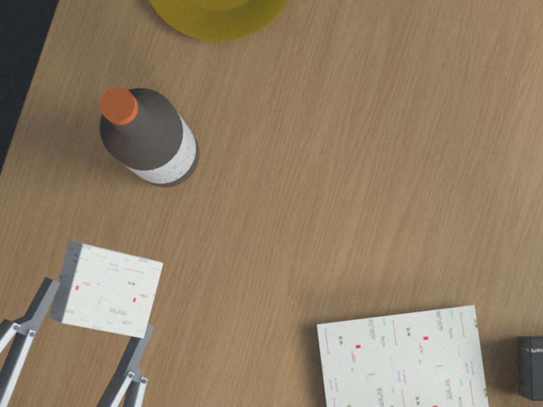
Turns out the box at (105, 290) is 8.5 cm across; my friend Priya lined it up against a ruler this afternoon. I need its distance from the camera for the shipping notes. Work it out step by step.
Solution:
True size: about 8.5 cm (as stated)
Edge pixels: (59, 280), (152, 302)
Size in pixels = sqrt((152 - 59)^2 + (302 - 280)^2) = 96 px
Focal length: about 1080 px
Distance from the camera = focal length * true size / size in pixels = 1080 * 8.5 / 96 = 95.6 cm
